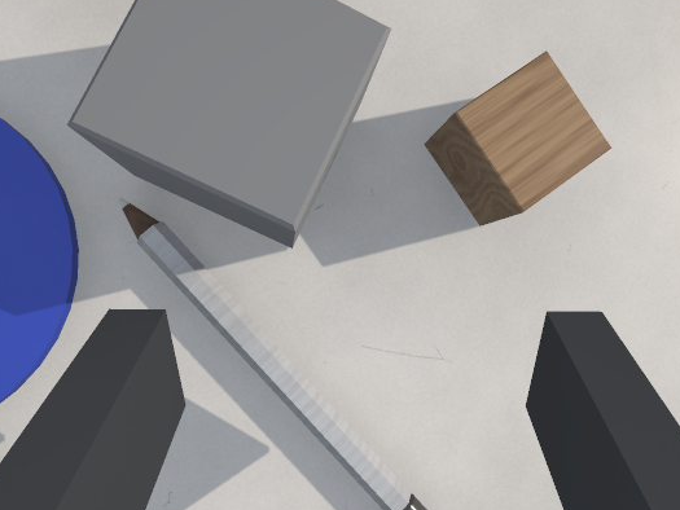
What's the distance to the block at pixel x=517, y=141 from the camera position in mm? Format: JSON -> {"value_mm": 120}
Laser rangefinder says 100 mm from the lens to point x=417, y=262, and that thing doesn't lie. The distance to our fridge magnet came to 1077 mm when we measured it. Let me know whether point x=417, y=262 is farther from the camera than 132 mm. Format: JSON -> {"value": false}
